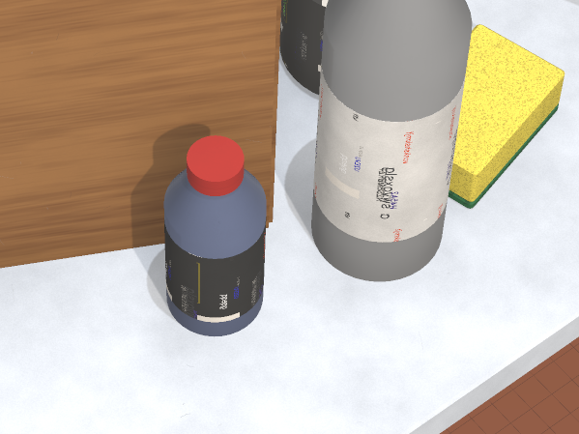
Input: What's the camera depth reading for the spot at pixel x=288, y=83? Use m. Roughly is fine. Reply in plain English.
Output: 1.4 metres or so.
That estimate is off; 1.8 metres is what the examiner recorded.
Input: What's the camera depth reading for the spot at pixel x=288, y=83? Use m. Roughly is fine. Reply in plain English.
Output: That's 1.8 metres.
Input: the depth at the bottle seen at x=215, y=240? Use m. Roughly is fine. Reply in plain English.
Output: The depth is 1.6 metres.
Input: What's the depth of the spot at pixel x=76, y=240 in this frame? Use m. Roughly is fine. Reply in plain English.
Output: The depth is 1.7 metres.
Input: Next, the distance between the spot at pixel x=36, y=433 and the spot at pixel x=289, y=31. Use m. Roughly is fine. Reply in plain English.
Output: I get 0.4 metres.
